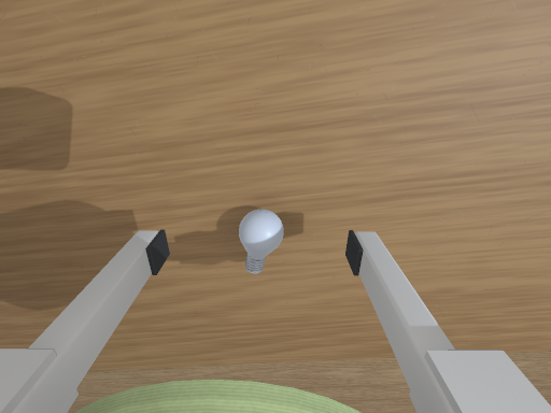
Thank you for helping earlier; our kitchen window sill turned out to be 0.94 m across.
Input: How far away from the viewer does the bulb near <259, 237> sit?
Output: 0.163 m
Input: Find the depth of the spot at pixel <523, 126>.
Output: 0.157 m
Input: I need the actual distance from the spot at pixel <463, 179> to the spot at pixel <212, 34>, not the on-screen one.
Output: 0.184 m
